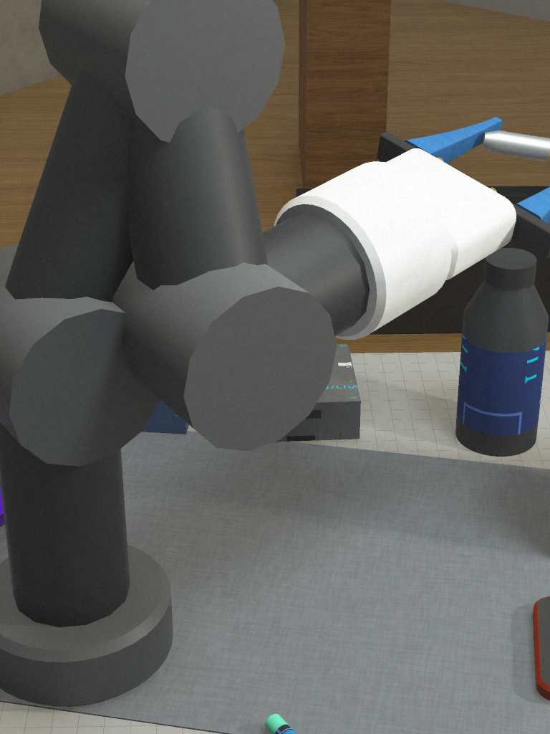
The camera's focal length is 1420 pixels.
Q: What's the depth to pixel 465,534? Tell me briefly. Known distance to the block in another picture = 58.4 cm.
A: Close to 79.9 cm.
